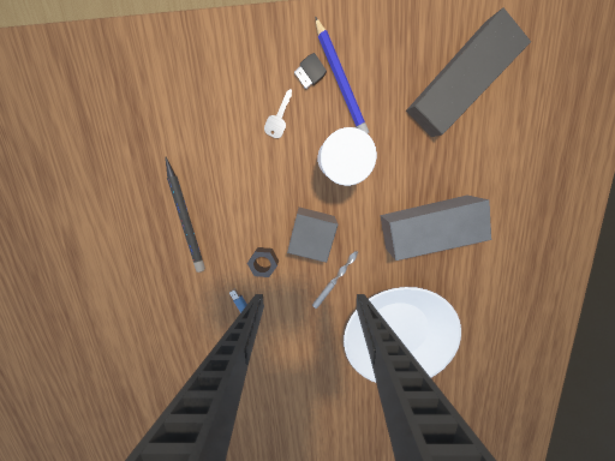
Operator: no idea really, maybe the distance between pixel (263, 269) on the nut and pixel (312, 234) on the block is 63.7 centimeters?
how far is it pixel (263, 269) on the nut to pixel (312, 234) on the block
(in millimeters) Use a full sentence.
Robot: A straight line from pixel (263, 269) on the nut to pixel (312, 234) on the block would be 91mm long.
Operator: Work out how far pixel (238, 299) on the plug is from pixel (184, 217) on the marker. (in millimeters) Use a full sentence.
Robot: From pixel (238, 299) on the plug to pixel (184, 217) on the marker it is 121mm.
